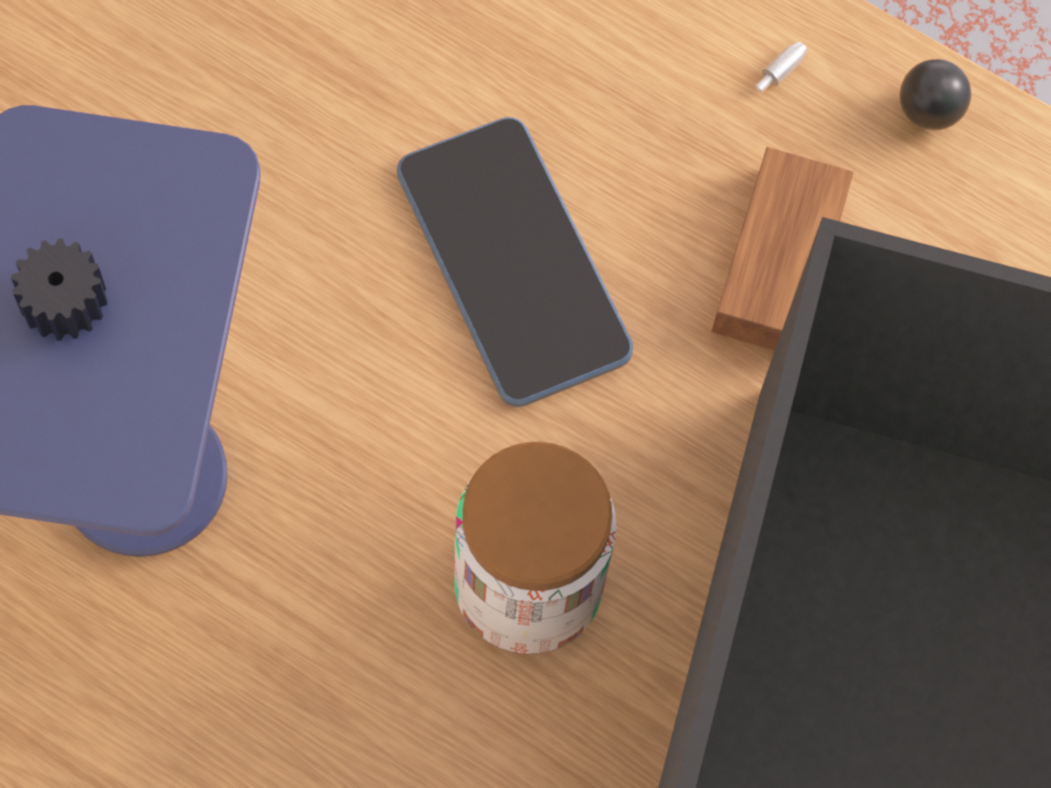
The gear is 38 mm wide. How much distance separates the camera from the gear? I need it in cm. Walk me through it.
Actual size = 3.8 cm (your figure)
Edge pixels: (18, 307), (100, 272)
Apparent size = √((100 − 18)² + (307 − 272)²) = 89 px
Focal length ≈ 2360 px
Depth = focal length × actual size / apparent size = 2360 × 3.8 / 89 = 100.8 cm
